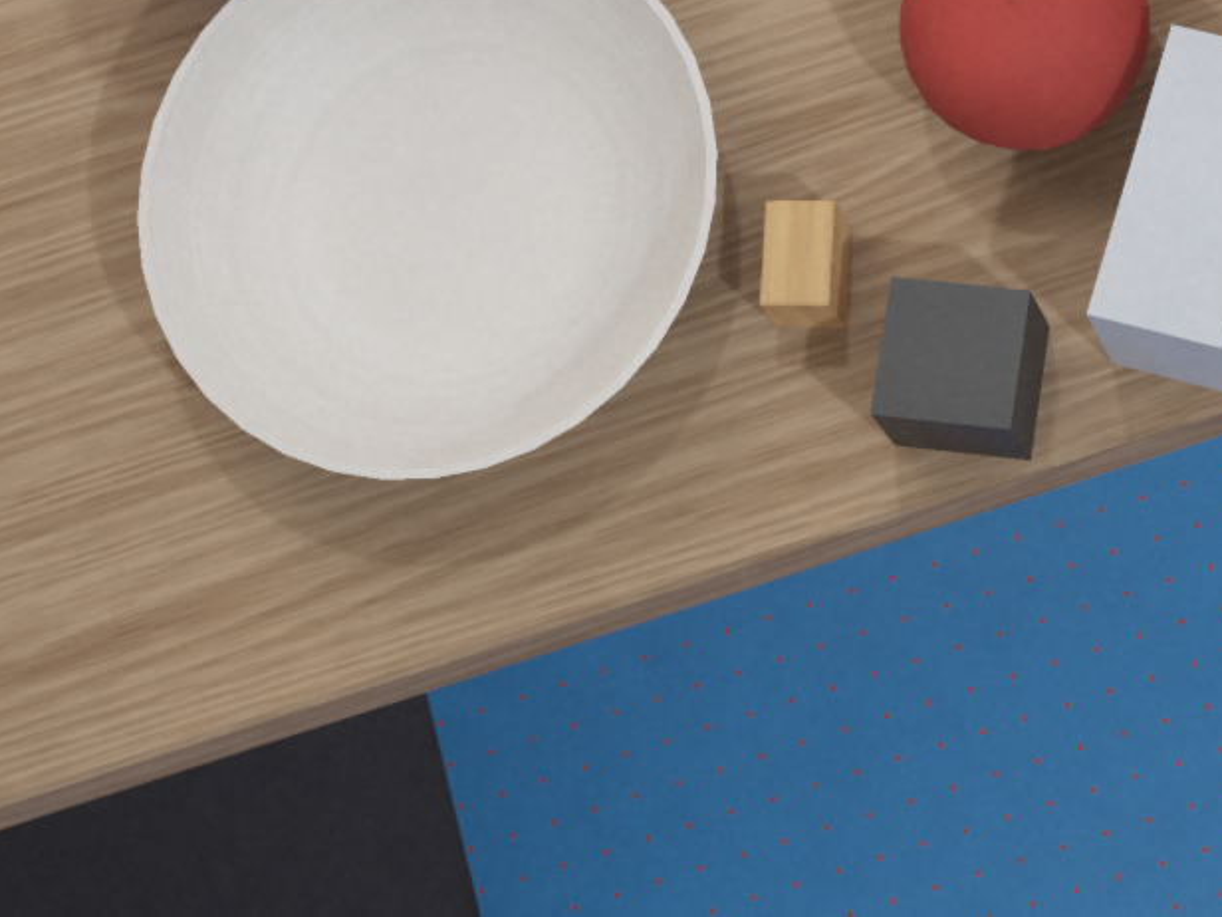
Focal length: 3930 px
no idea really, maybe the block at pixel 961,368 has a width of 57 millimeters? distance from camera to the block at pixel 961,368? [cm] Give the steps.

Physical size ≈ 4.6 cm
Endpoints: (878, 358), (1042, 377)
Size in pixels = sqrt((1042 - 878)^2 + (377 - 358)^2) = 165 px
Distance = focal length * physical size / size in pixels = 3930 * 4.6 / 165 = 109.6 cm
